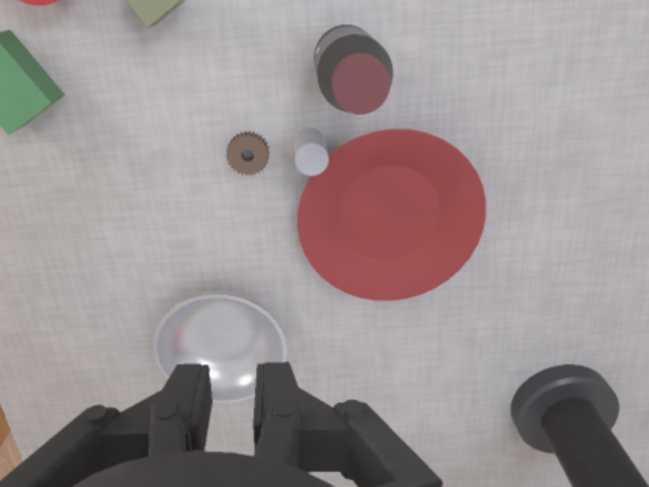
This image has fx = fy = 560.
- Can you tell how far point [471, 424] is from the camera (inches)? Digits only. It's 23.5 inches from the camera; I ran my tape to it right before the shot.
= 23.5
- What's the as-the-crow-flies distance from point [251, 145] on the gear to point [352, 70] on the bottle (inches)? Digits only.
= 5.6
